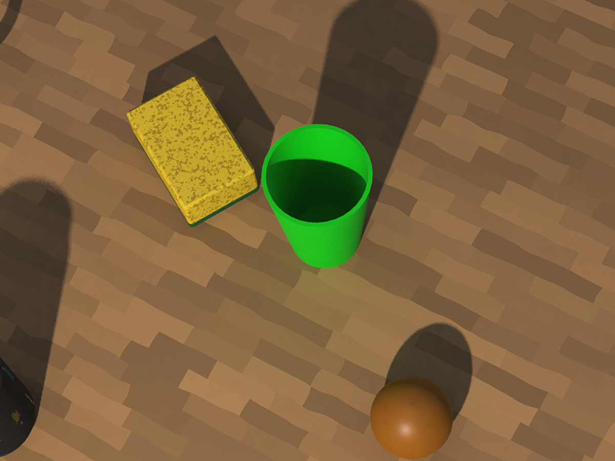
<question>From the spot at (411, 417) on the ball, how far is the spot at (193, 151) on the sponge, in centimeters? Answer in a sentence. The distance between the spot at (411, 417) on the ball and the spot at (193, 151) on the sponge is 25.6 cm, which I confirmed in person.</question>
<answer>The spot at (411, 417) on the ball and the spot at (193, 151) on the sponge are 25.6 cm apart.</answer>
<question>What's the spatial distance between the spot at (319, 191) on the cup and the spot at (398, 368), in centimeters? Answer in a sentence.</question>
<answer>A straight line from the spot at (319, 191) on the cup to the spot at (398, 368) would be 14 cm long.</answer>
